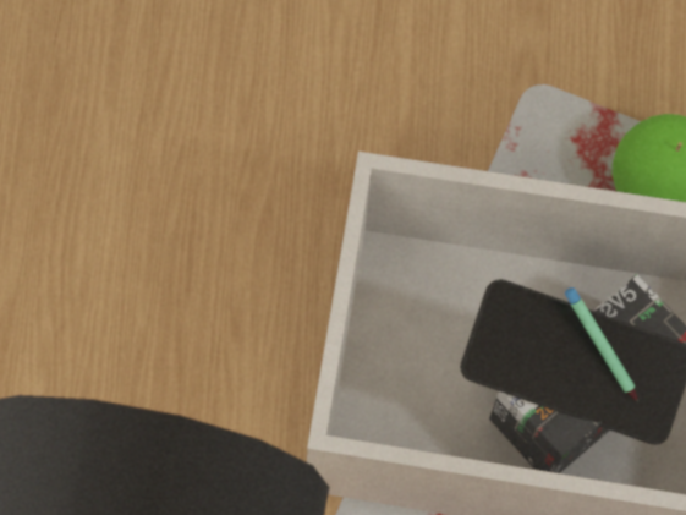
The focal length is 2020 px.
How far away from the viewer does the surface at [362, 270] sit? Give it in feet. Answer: 4.6 ft
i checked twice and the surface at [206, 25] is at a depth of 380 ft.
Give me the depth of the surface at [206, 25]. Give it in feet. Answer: I think there's been a mix-up: it looks like 4.8 ft, not 380 ft.
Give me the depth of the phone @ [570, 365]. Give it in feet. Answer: 4.2 ft
